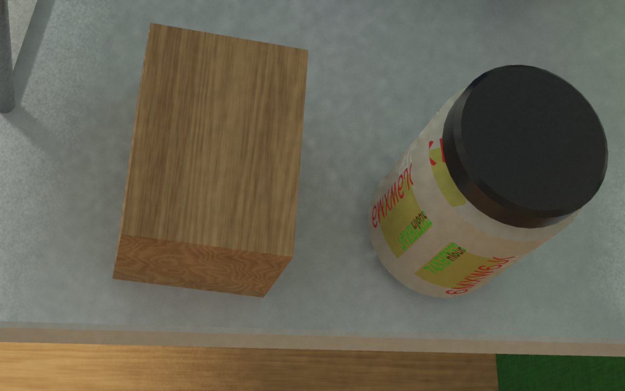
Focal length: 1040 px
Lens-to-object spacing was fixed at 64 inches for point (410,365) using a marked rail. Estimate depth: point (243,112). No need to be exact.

The camera is 18 inches from point (243,112).

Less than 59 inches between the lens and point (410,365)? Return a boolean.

false

